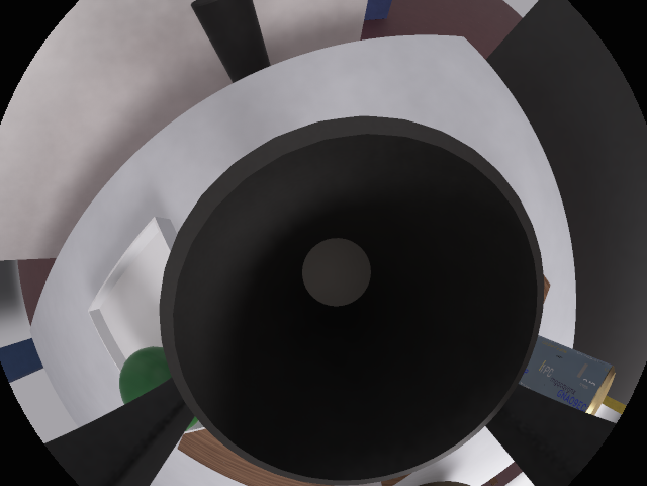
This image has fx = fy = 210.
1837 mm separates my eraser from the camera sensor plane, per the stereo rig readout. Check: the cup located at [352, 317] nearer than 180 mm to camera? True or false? true
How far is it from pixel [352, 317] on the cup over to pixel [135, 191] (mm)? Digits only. 208
